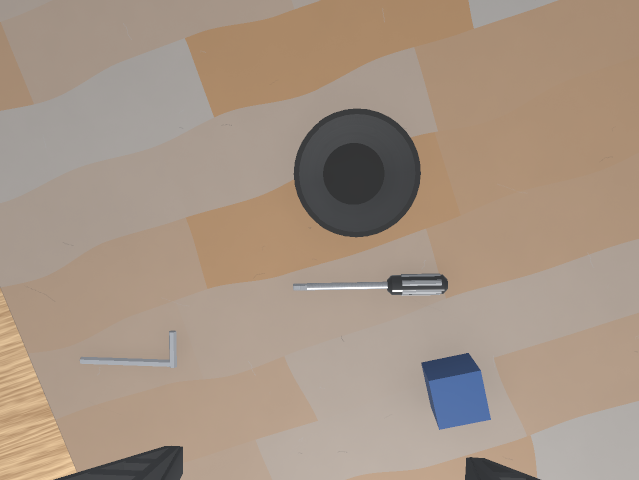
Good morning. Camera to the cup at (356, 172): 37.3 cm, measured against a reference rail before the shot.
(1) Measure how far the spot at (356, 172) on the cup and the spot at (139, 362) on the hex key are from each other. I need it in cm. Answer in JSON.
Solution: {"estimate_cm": 21.6}
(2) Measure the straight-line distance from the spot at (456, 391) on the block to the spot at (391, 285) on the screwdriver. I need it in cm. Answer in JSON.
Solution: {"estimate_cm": 8.3}
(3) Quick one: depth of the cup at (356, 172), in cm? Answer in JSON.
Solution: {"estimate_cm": 37.3}
